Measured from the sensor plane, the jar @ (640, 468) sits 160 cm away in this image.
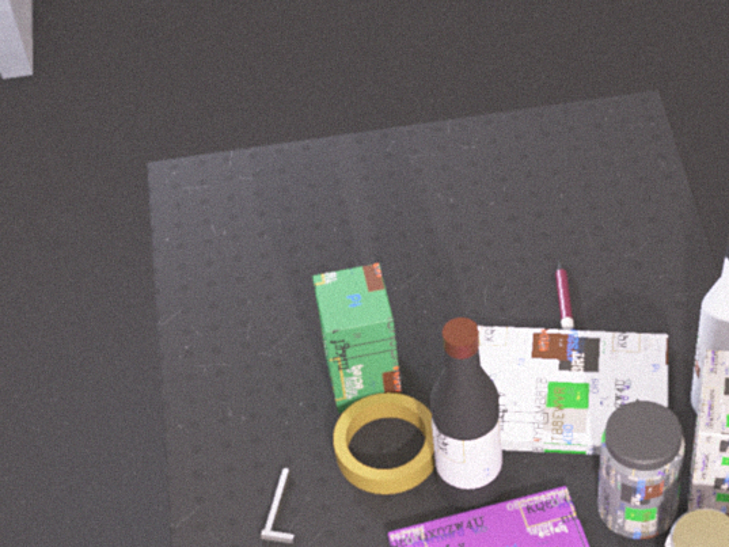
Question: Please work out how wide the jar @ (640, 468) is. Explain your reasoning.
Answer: Depth = 160.0 cm (from the question)
Edges: (601, 467), (681, 471)
Apparent size = √((681 − 601)² + (471 − 467)²) = 80 px
Focal length ≈ 1720 px
Physical size = depth × apparent size / focal length = 160.0 × 80 / 1720 = 7.4 cm
